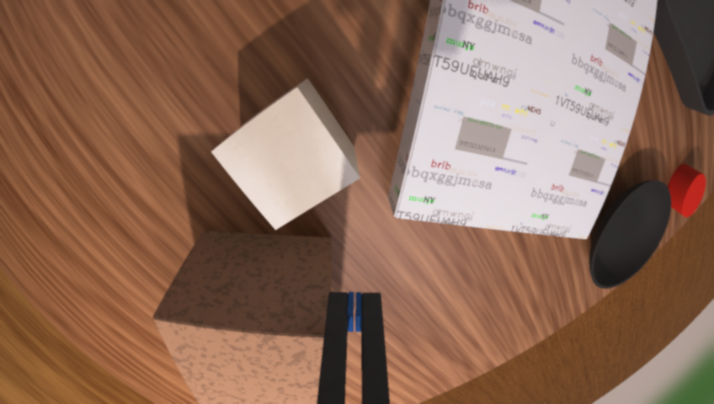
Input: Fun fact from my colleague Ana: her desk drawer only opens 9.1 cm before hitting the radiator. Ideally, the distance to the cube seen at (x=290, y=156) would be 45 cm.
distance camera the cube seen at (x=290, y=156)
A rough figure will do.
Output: 12 cm.
